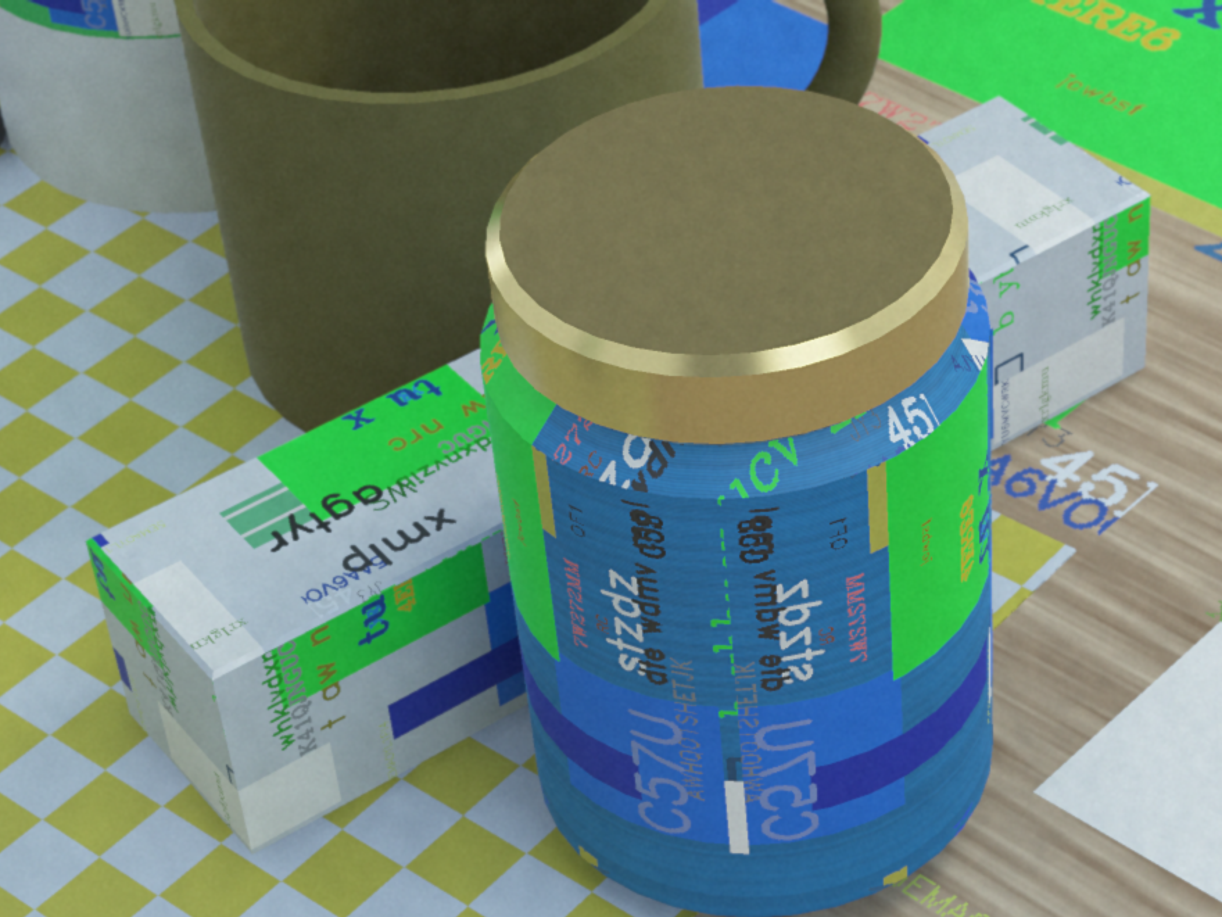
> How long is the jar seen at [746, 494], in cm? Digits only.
12
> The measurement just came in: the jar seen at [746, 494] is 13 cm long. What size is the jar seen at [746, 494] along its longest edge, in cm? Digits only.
13
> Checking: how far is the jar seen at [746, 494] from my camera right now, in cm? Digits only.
45
